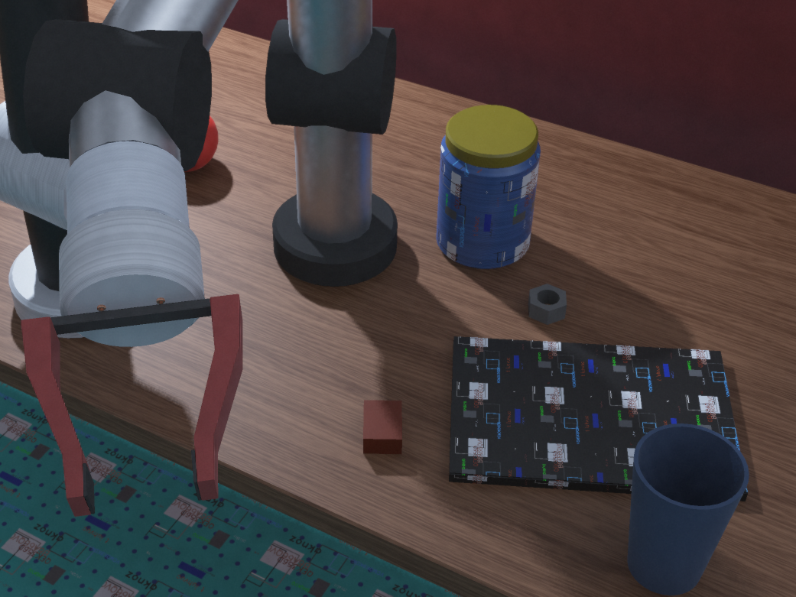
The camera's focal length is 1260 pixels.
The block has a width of 3.1 centimetres.
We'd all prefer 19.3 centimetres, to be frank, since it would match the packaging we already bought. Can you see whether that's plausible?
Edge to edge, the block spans 3.1 centimetres.
